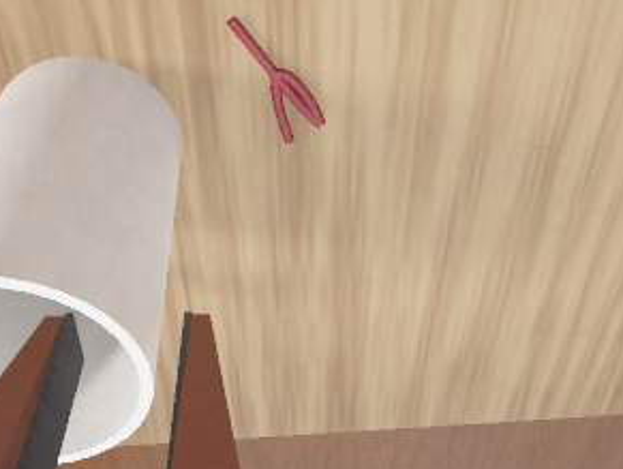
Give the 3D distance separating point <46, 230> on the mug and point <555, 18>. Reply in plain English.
In the real scene, point <46, 230> on the mug and point <555, 18> are separated by 18 cm, point to point.

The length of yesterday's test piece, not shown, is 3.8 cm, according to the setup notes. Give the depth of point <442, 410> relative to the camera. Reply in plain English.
Point <442, 410> has a depth from the camera of 36.1 cm.

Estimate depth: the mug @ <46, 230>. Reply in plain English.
Seen from the camera, the mug @ <46, 230> lies at a depth of 14.2 cm.

